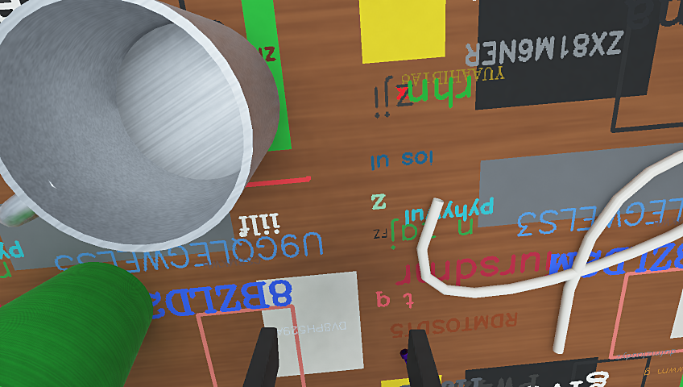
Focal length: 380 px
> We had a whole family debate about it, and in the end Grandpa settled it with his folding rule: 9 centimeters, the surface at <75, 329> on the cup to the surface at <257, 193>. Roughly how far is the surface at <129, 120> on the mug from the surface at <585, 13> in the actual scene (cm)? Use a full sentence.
Measured in 3D, the distance from the surface at <129, 120> on the mug to the surface at <585, 13> is 20.6 cm.
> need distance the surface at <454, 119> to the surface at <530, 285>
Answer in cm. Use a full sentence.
A string stretched from the surface at <454, 119> to the surface at <530, 285> would measure 10.1 cm.
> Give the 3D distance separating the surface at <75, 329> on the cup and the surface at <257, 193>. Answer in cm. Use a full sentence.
Measured point to point, the surface at <75, 329> on the cup and the surface at <257, 193> are 9 cm apart.
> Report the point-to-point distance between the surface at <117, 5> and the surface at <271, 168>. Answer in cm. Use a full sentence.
The 3D distance between the surface at <117, 5> and the surface at <271, 168> comes to 9 cm.
